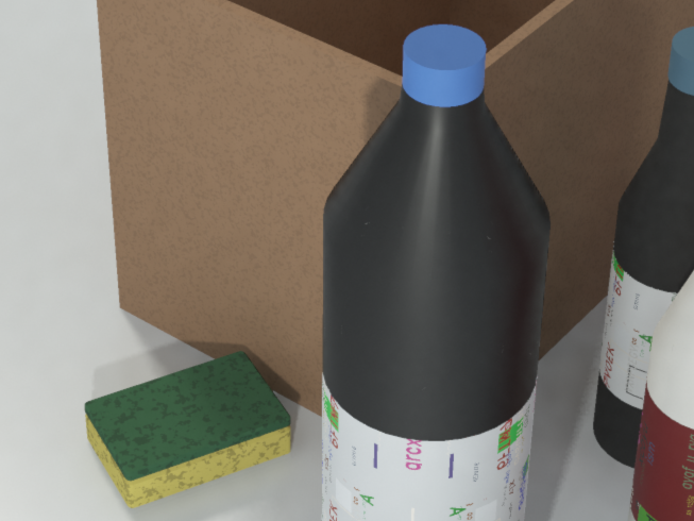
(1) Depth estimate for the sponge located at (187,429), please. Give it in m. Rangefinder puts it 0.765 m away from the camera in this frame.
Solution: 0.765
